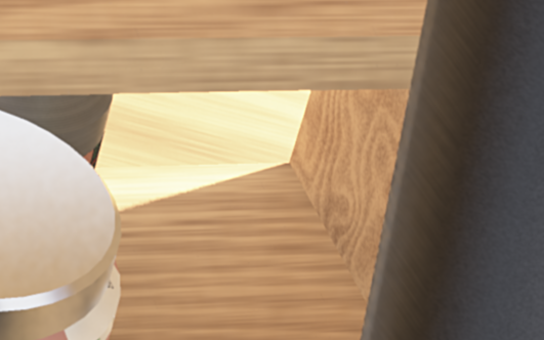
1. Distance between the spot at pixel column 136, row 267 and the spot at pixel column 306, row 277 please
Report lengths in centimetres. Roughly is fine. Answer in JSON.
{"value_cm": 5}
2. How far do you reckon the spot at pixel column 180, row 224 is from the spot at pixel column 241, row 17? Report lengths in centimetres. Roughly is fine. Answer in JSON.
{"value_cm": 30}
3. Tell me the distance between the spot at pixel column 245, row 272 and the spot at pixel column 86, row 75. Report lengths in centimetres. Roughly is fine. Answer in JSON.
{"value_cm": 30}
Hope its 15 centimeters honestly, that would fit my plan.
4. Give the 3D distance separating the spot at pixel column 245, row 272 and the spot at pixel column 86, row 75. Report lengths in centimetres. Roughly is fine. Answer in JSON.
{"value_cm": 30}
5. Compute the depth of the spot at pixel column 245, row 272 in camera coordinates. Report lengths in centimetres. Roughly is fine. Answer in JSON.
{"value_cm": 94}
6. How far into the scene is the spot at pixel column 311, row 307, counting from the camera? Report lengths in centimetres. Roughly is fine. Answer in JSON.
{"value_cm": 94}
